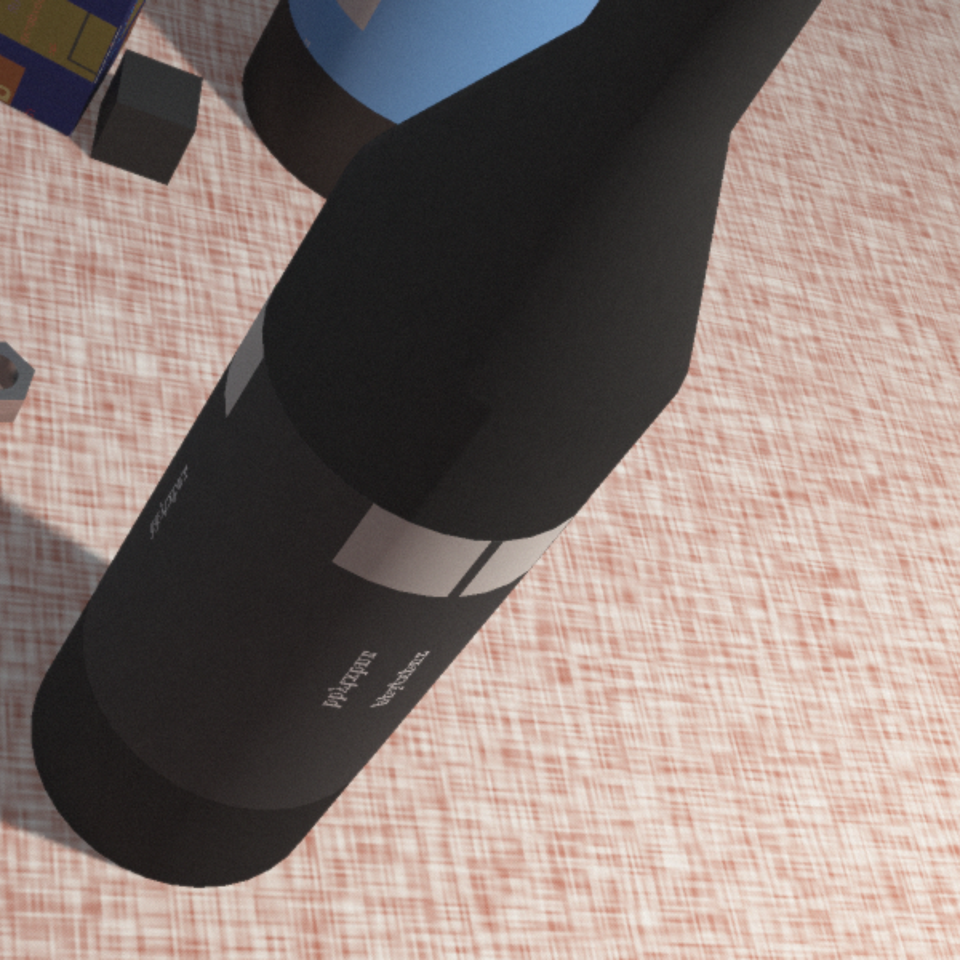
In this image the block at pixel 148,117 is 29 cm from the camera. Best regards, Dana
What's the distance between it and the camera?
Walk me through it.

Depth = 29.0 cm (from the question)
So the depth is 29.0 cm.
